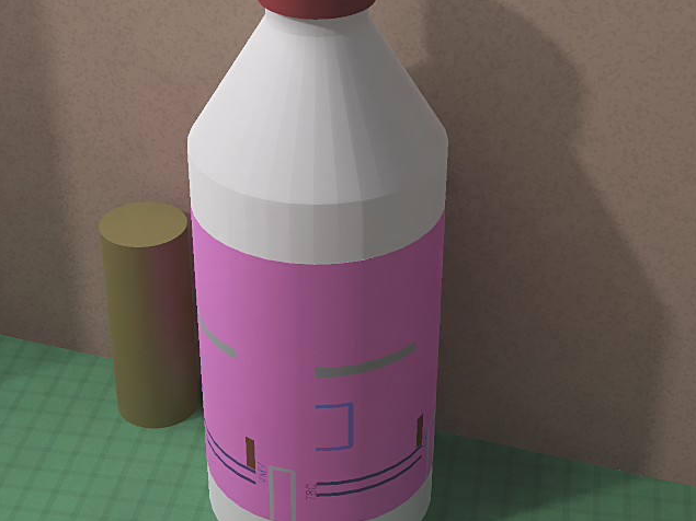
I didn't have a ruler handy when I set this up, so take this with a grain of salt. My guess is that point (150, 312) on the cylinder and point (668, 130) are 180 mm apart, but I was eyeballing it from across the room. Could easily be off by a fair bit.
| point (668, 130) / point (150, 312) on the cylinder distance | 167 mm |
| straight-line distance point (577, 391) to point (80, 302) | 172 mm |
